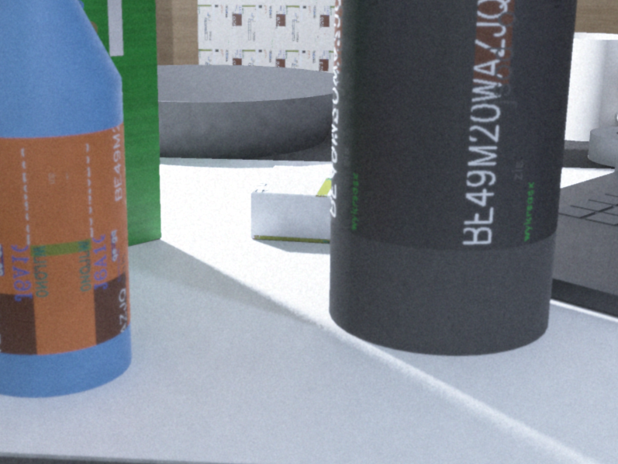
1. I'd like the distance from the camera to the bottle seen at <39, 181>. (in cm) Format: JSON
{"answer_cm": 28.5}
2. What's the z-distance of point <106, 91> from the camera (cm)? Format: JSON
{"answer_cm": 29.4}
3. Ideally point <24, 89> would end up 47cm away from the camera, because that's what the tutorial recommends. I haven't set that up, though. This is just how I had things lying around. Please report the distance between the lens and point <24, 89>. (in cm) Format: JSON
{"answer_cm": 27.7}
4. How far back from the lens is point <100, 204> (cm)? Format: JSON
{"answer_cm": 29.9}
